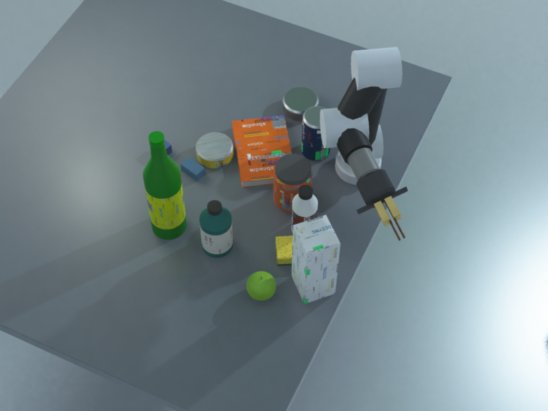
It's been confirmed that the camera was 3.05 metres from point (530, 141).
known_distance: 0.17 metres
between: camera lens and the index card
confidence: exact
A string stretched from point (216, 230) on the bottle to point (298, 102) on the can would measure 0.45 metres.
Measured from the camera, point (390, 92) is 2.35 metres away.
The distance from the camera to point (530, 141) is 3.05 metres.
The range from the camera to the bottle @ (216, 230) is 2 metres.
